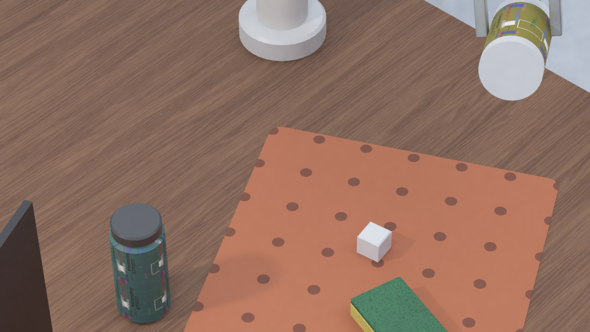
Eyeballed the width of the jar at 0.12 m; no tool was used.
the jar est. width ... 0.06 m
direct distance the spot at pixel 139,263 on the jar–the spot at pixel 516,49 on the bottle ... 0.46 m
